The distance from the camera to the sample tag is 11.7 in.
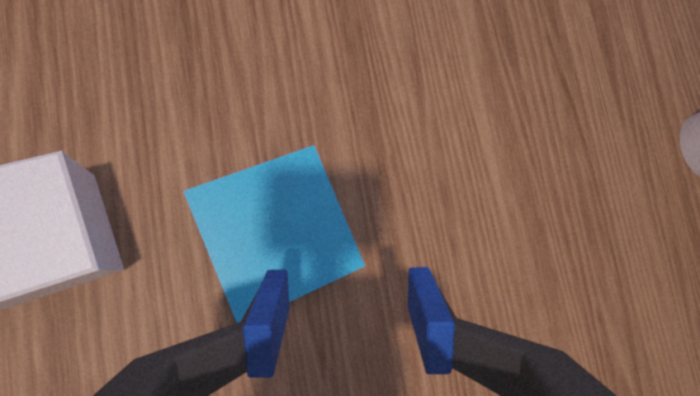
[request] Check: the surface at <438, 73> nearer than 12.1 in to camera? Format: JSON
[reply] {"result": true}
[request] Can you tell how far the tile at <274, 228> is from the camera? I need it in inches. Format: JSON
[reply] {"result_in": 8.1}
